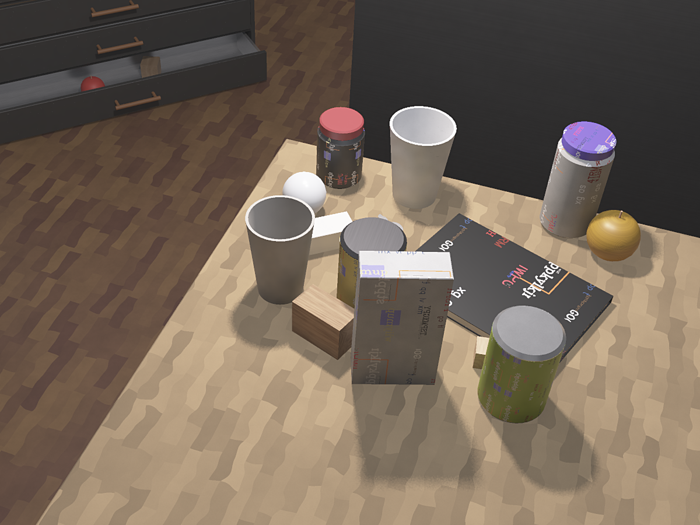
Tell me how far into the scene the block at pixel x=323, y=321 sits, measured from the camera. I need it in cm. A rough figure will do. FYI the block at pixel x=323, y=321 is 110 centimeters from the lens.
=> 110 centimeters
